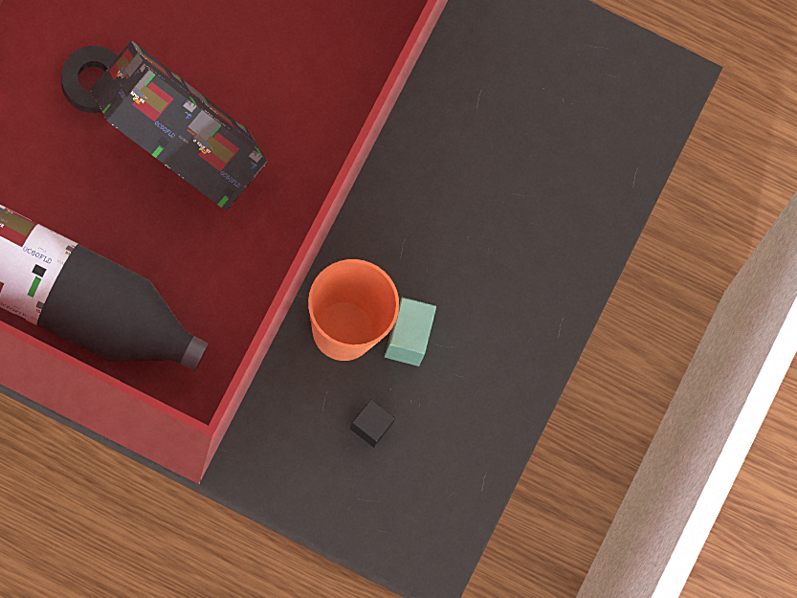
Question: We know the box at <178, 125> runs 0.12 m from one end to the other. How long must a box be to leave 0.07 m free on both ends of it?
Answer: 0.26 m.

